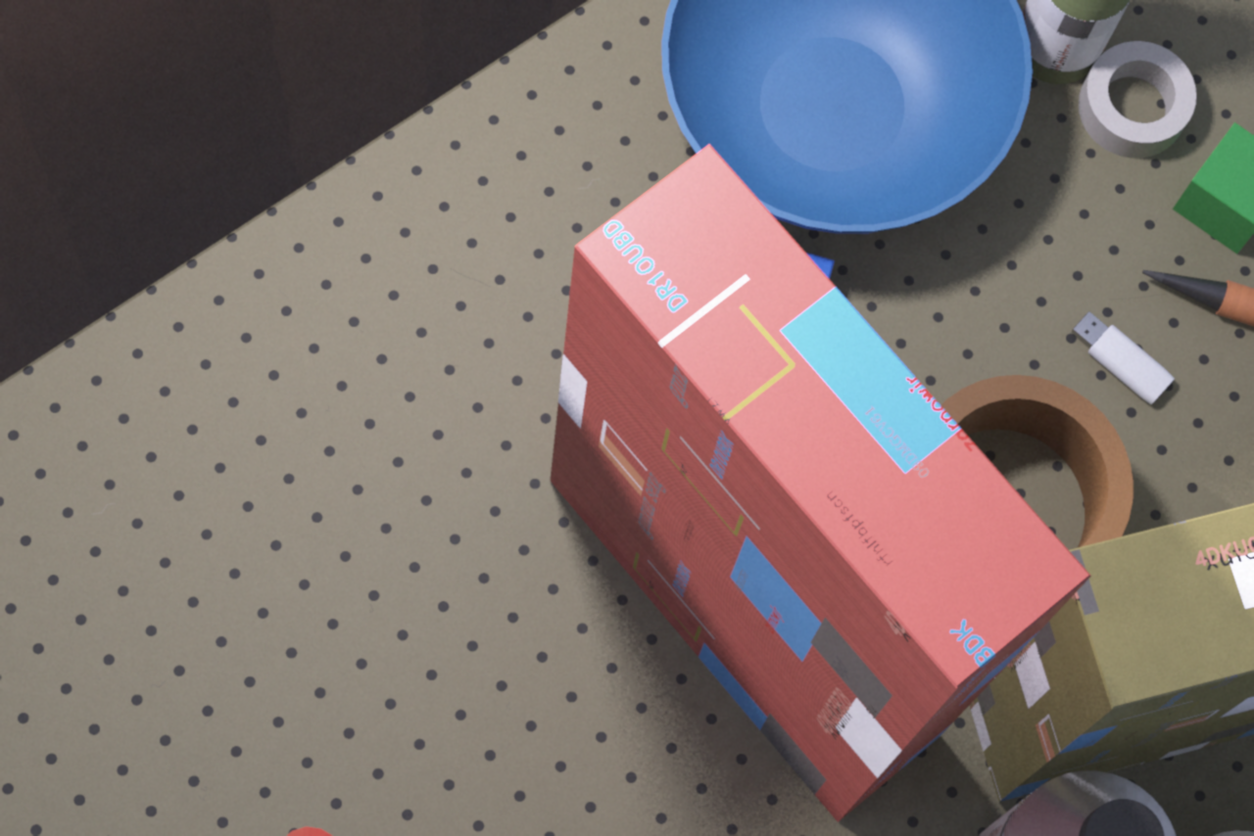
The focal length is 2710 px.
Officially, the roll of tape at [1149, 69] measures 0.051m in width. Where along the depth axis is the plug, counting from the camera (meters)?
1.254

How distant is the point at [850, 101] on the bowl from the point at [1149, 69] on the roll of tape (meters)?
0.144

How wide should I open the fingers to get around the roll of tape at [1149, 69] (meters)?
0.051

